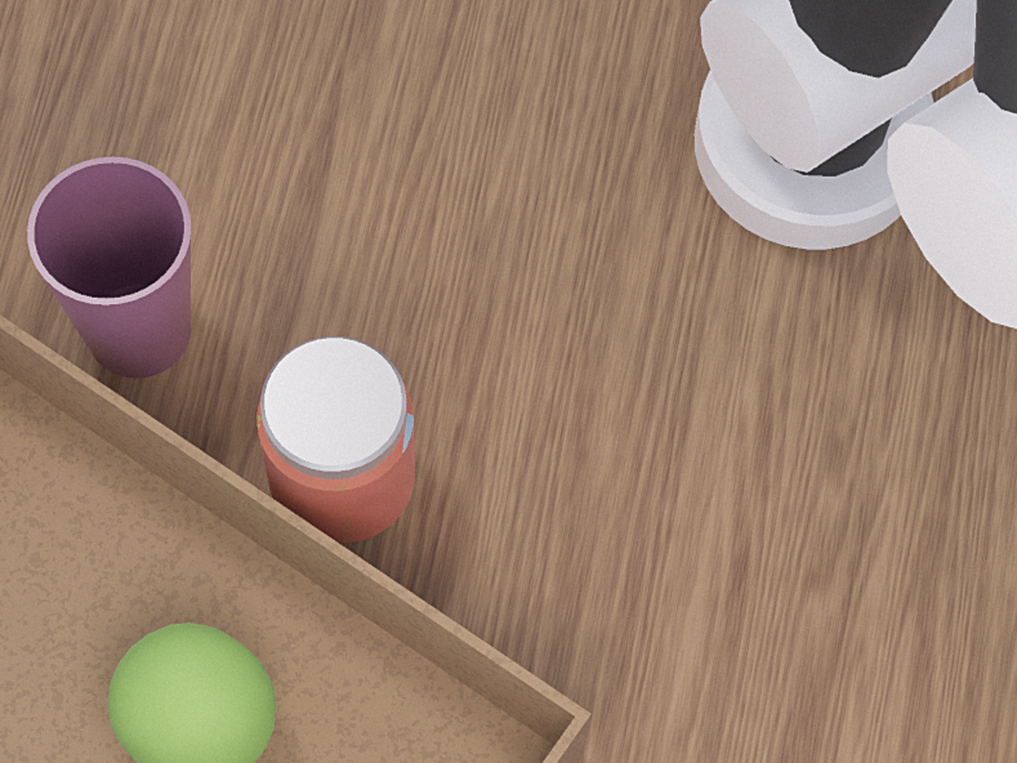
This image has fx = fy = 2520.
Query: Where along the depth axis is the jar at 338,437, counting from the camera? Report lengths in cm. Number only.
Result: 113.6
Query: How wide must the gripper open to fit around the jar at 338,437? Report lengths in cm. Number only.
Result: 6.9
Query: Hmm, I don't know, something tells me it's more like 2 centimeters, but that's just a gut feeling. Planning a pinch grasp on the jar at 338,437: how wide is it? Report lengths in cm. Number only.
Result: 6.9
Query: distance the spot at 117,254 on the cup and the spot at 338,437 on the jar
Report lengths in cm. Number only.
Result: 17.8
